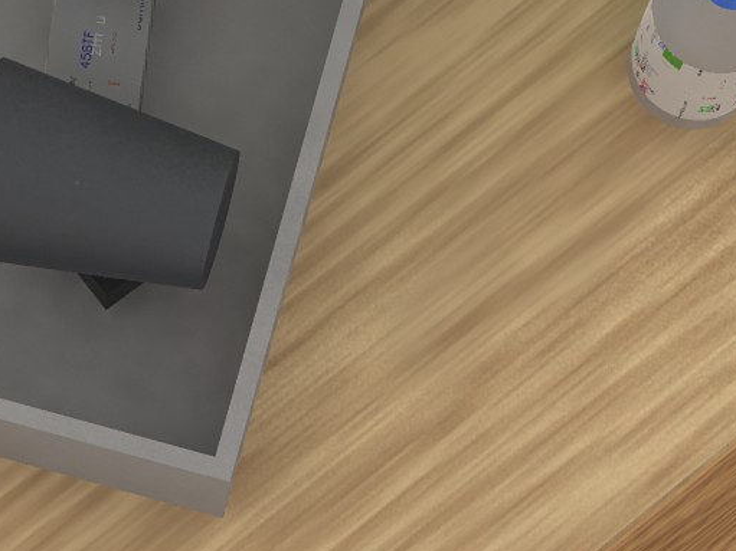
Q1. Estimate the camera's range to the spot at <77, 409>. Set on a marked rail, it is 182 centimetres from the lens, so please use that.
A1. 182 centimetres

